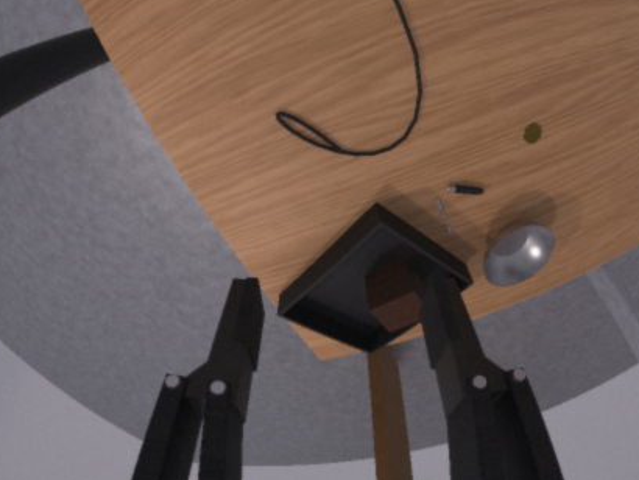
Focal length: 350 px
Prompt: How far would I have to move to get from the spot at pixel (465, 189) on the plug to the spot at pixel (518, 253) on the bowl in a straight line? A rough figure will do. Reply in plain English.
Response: As the crow flies, the spot at pixel (465, 189) on the plug to the spot at pixel (518, 253) on the bowl is 6 inches.

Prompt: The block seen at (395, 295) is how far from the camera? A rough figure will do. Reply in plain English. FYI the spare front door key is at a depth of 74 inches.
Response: Seen from the camera, the block seen at (395, 295) lies at a depth of 16 inches.

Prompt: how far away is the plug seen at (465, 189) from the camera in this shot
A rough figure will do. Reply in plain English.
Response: Seen from the camera, the plug seen at (465, 189) lies at a depth of 14 inches.

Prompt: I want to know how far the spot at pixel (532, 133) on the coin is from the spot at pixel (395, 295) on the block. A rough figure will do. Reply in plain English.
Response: Straight-line distance, the spot at pixel (532, 133) on the coin to the spot at pixel (395, 295) on the block: 10 inches.

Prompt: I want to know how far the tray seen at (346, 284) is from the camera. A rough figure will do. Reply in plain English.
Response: The camera sees the tray seen at (346, 284) at a depth of 18 inches.

